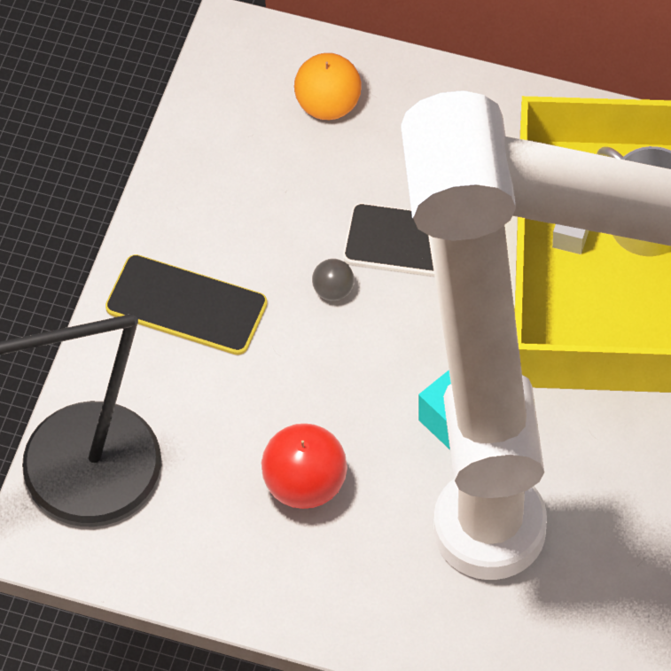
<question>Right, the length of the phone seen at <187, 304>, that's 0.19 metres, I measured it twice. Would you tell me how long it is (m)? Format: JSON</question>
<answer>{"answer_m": 0.19}</answer>
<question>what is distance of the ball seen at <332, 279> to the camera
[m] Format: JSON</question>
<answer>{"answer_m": 4.23}</answer>
